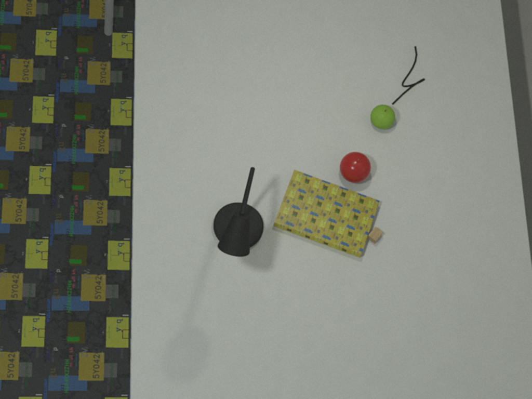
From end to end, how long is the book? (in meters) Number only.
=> 0.24
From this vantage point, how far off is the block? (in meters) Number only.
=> 3.55
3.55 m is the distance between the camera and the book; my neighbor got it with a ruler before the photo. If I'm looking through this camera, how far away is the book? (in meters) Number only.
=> 3.55
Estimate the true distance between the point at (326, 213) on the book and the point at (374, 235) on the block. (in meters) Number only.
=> 0.14
